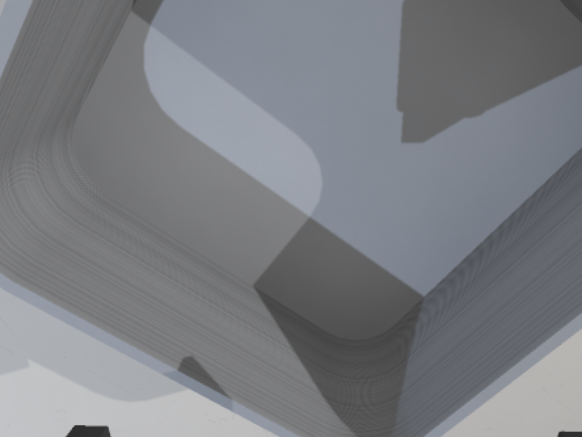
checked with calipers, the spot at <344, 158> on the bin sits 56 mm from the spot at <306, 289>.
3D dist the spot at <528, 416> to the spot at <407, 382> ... 94 mm.
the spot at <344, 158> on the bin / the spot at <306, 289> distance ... 56 mm.
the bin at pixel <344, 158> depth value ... 168 mm.
